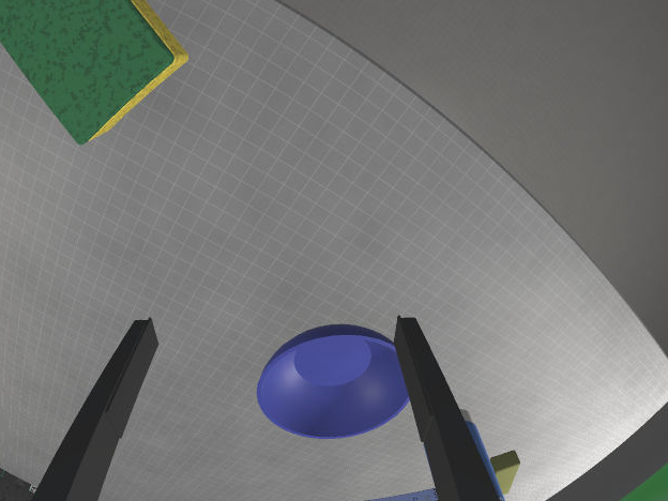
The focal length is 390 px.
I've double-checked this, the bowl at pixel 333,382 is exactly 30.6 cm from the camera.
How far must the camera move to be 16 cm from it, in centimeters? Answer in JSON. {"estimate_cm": 14.6}
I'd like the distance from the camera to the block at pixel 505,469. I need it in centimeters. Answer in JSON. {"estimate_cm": 39.6}
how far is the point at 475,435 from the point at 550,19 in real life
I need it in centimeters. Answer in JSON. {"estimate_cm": 94.1}
